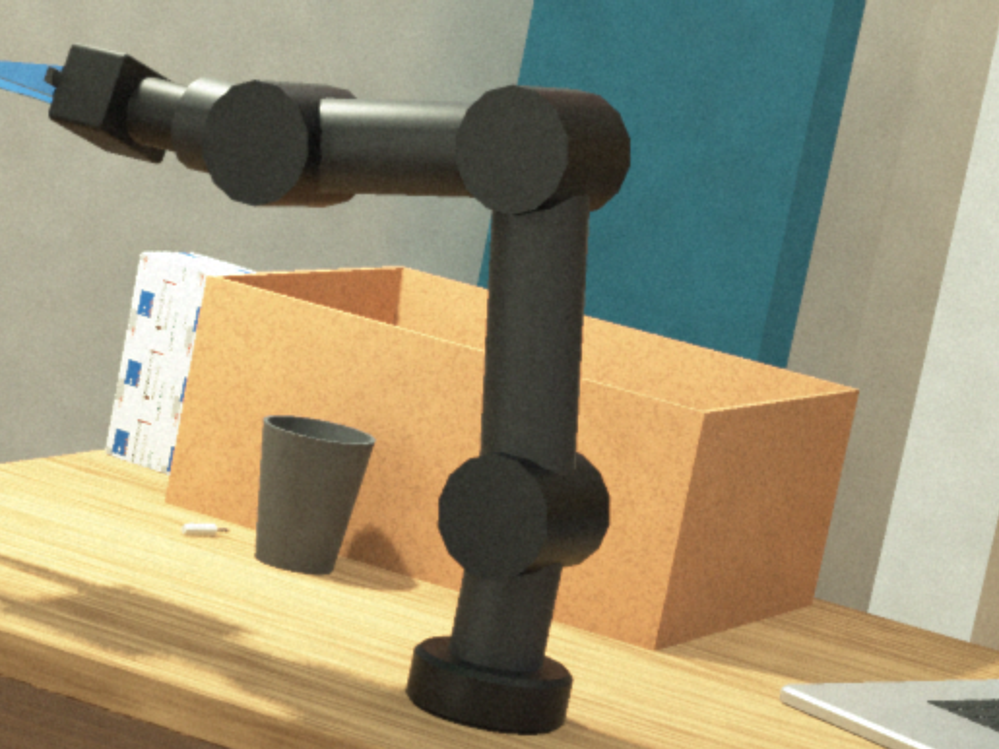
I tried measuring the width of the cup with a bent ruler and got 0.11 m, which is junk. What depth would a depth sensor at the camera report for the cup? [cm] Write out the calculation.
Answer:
Actual size ≈ 6.5 cm
Edges: (259, 483), (351, 507)
Size in pixels = √((351 - 259)² + (507 - 483)²) = 95 px
Focal length ≈ 3630 px
Distance from the camera = focal length × actual size / size in pixels = 3630 × 6.5 / 95 = 248.4 cm
